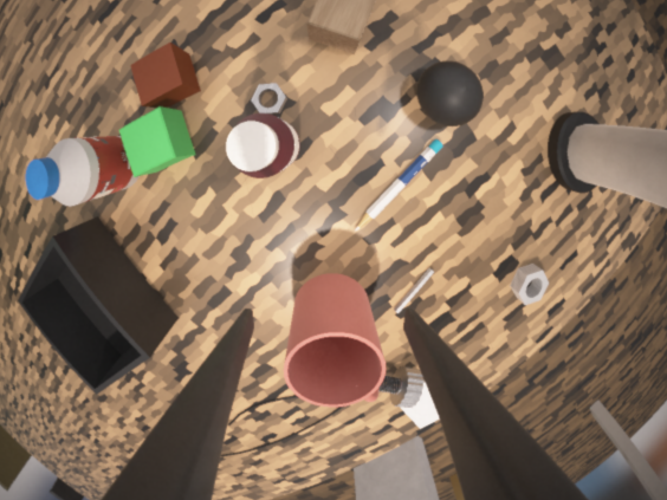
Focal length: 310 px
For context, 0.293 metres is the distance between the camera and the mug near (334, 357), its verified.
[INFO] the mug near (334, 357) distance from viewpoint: 0.293 metres
